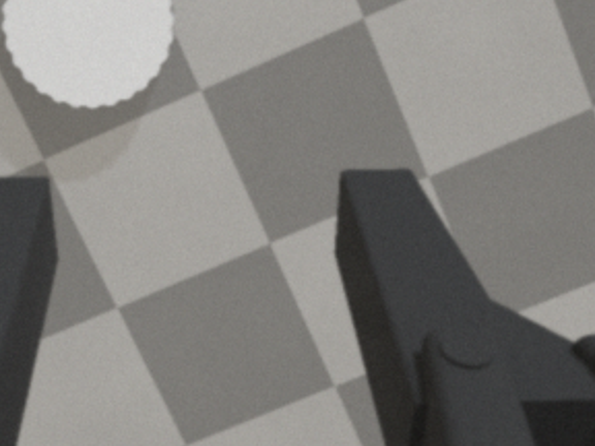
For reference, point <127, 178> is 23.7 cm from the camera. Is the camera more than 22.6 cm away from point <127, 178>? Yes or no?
yes
